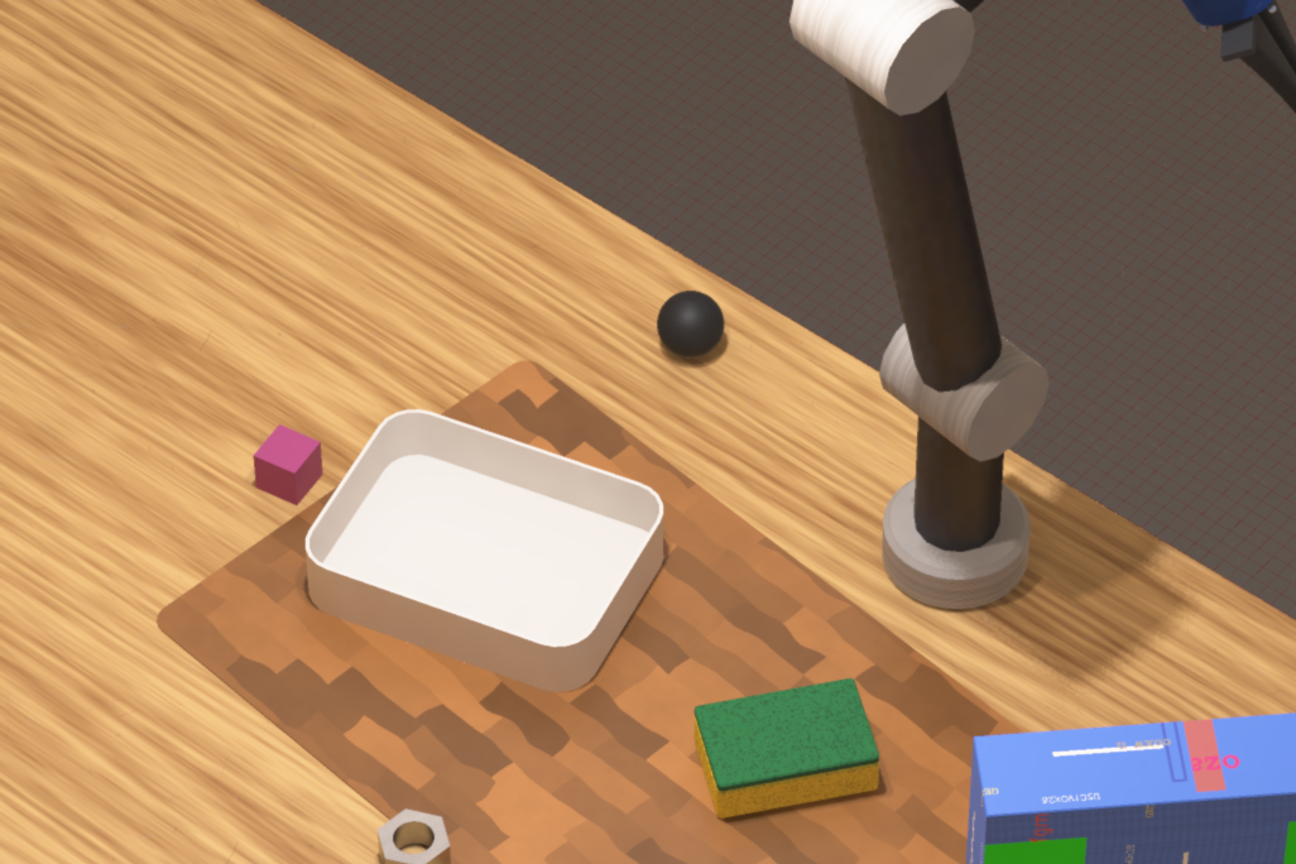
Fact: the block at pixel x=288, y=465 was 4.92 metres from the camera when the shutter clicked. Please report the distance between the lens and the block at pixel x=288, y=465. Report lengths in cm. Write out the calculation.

Depth = 492.0 cm (your figure)
No estimate is needed, so the answer is 492.0 cm.
